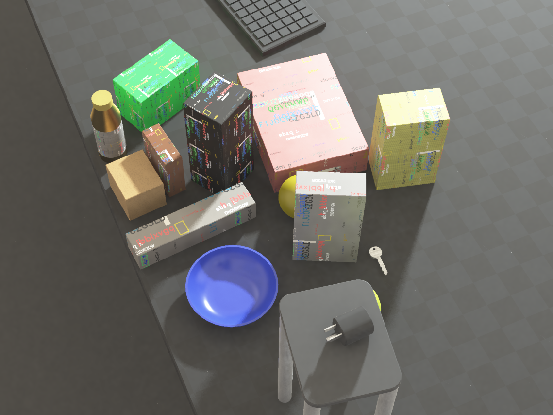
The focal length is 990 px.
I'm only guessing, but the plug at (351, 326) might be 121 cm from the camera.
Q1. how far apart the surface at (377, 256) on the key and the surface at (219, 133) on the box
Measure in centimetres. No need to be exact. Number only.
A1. 30

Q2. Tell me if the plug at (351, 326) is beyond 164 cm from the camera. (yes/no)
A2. no

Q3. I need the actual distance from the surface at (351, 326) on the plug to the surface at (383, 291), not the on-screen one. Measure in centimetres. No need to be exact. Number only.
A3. 36

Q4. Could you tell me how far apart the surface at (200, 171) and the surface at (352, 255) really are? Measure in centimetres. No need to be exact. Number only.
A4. 26

